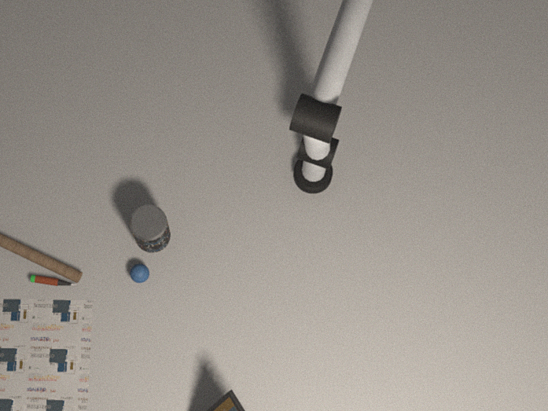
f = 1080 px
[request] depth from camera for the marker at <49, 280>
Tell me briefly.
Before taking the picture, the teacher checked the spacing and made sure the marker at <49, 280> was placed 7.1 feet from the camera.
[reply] The depth is 7.1 feet.
